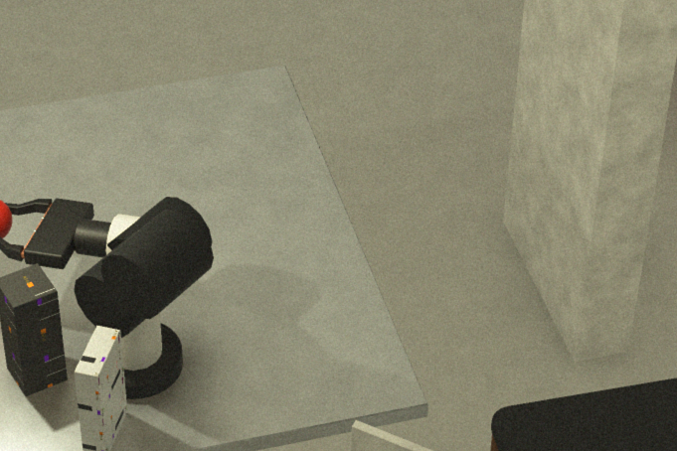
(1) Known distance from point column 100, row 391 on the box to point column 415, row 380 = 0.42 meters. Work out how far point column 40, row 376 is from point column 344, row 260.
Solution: 0.46 meters
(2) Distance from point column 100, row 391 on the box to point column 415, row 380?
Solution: 0.42 meters
